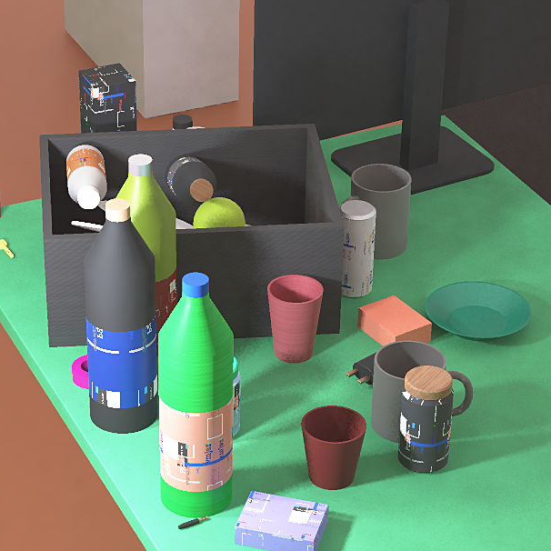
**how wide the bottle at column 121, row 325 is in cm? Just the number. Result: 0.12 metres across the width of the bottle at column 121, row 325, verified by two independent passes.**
12

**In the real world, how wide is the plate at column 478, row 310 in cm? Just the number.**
20

